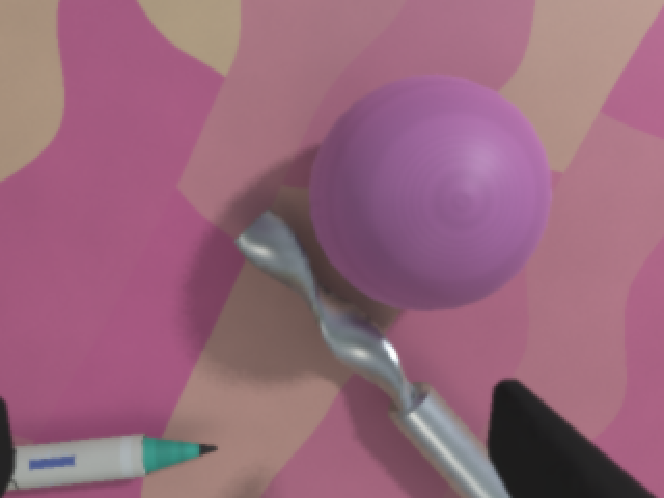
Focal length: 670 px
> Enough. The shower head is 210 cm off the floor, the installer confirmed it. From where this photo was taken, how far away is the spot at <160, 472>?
13.8 cm
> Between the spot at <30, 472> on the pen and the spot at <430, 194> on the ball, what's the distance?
9.3 cm
